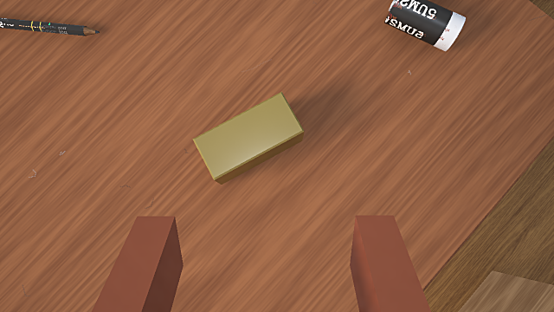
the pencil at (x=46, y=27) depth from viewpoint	12in.
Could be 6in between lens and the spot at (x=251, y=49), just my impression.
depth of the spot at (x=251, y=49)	12in.
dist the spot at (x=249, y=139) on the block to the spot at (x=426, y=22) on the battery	6in.
